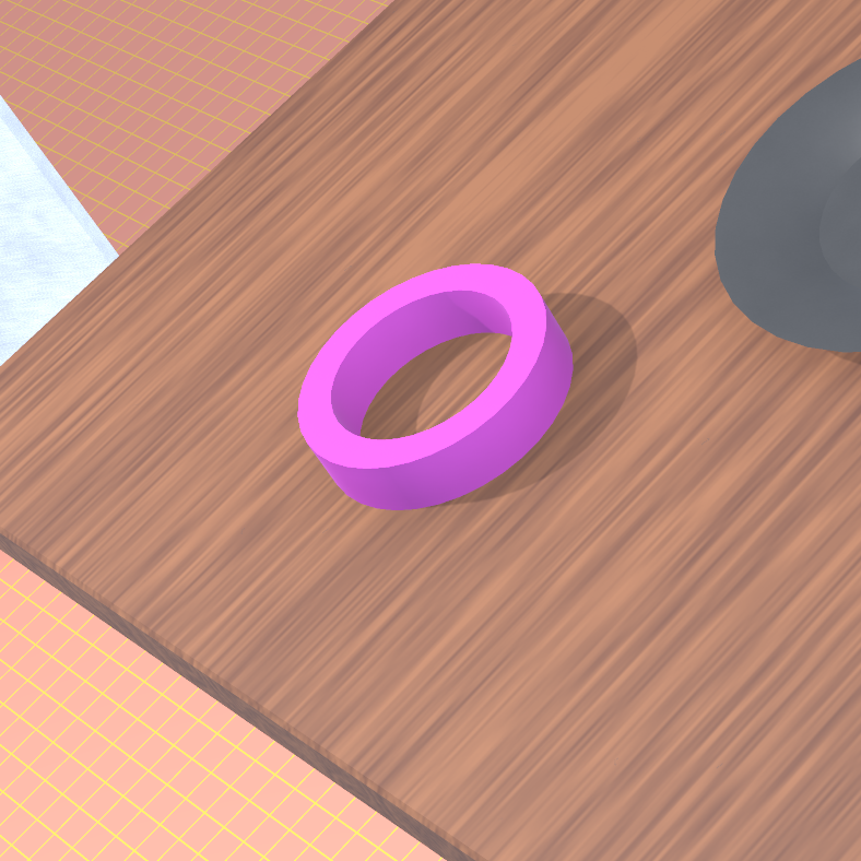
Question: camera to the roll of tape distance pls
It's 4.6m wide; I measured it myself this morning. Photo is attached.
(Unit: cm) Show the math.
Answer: 4.6m can't be right, so I'll go by the picture.
Physical size ≈ 10.2 cm
Opposite edges: (323, 462), (550, 311)
Size in pixels = √((550 − 323)² + (462 − 311)²) = 273 px
Focal length ≈ 2980 px
Depth = focal length × physical size ÷ size in pixels = 2980 × 10.2 ÷ 273 = 111.3 cm
